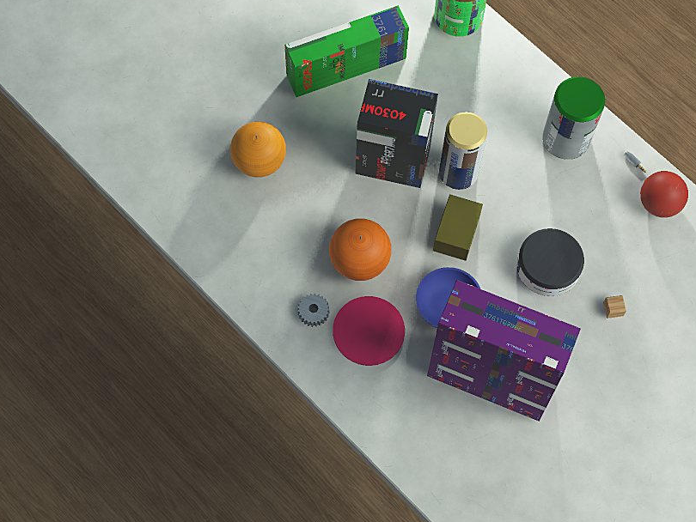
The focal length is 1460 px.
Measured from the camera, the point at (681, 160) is 278 cm away.
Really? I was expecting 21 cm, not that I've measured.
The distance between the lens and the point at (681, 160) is 278 cm.
